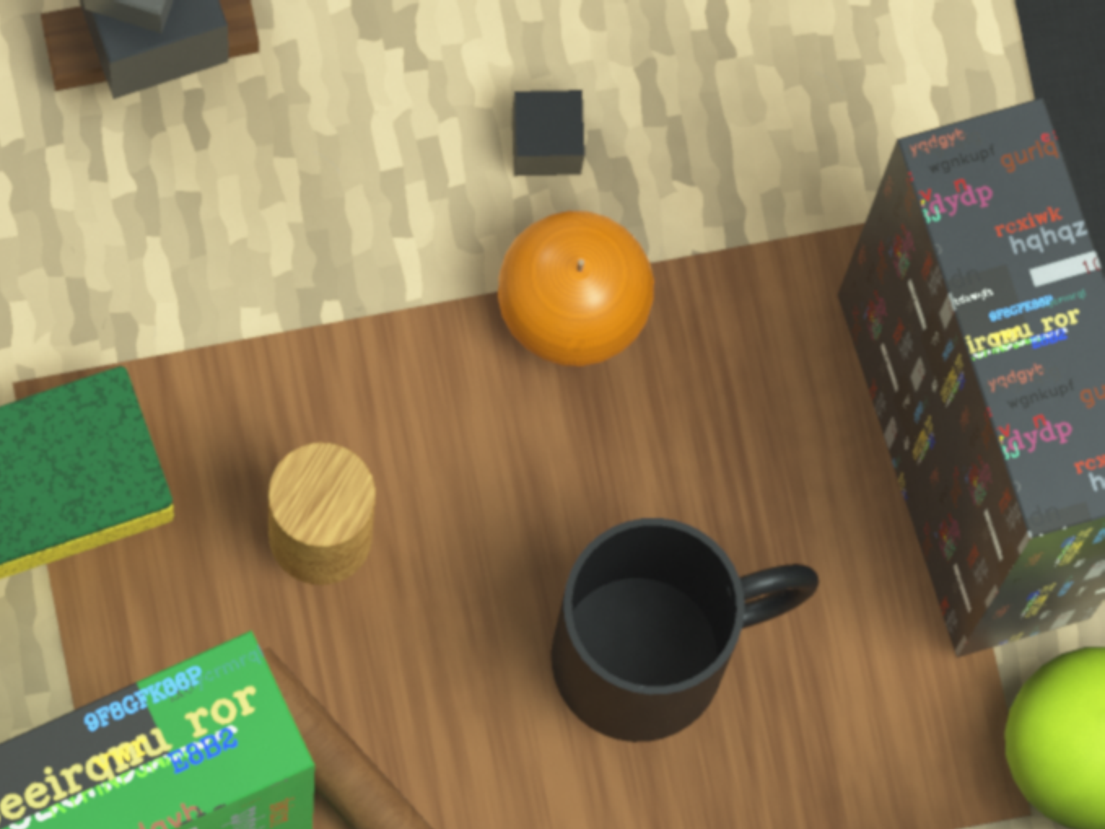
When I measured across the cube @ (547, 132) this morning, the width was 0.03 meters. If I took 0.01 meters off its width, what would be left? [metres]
0.02 meters.
